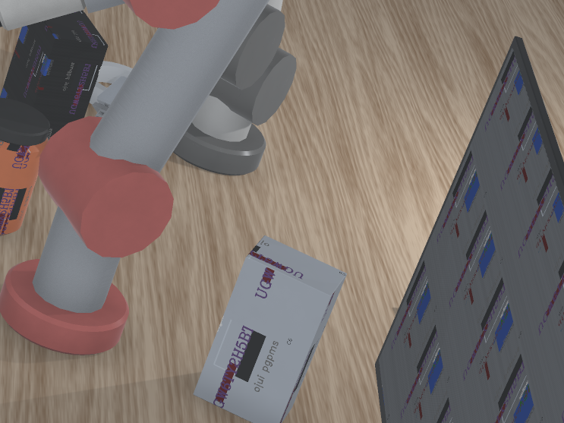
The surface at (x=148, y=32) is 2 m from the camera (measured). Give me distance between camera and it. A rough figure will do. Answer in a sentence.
The answer is 2 m.
